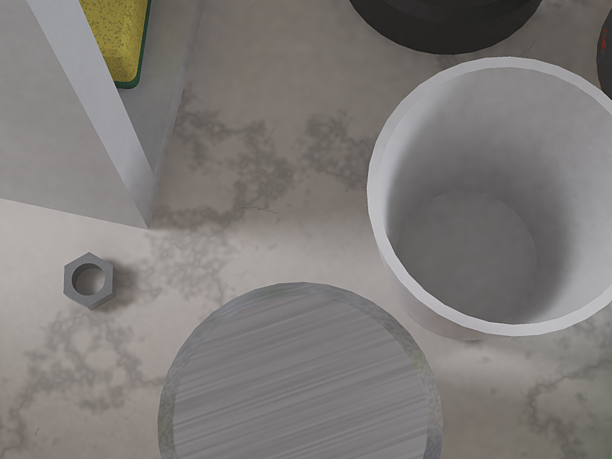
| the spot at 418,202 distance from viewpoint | 40 cm |
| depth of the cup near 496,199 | 40.6 cm |
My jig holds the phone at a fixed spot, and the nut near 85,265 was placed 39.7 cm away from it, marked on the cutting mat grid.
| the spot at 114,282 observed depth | 39.8 cm |
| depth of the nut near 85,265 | 39.7 cm |
